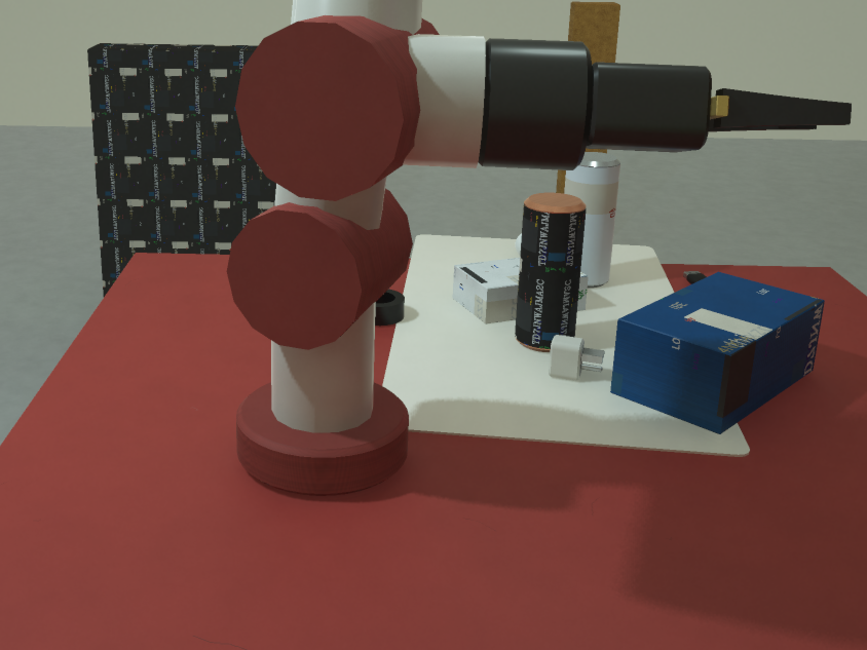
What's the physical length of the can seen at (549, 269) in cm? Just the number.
14
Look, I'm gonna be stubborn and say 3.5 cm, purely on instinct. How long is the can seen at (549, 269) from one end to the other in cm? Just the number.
14
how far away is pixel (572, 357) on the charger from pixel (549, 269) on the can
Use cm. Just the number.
8.1
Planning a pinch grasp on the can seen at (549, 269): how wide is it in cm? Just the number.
5.1
